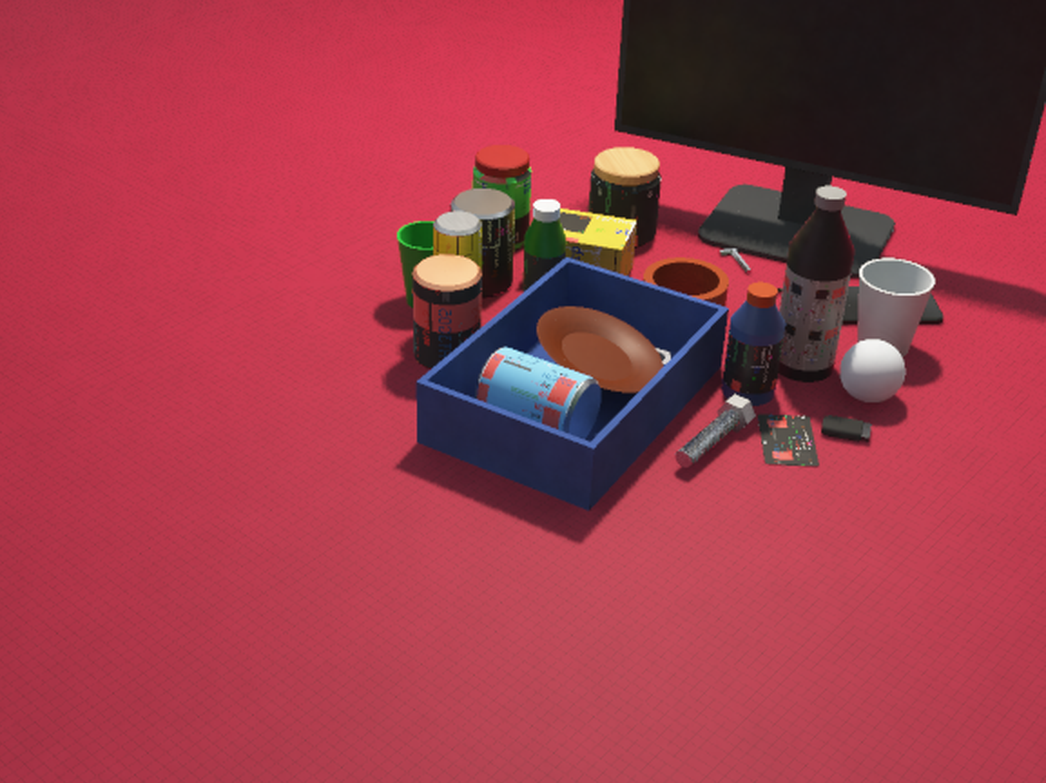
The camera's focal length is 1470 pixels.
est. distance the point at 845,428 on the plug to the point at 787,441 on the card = 6 centimeters.
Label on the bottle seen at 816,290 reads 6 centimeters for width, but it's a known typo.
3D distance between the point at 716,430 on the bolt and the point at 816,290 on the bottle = 19 centimeters.
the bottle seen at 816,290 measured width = 7 centimeters.
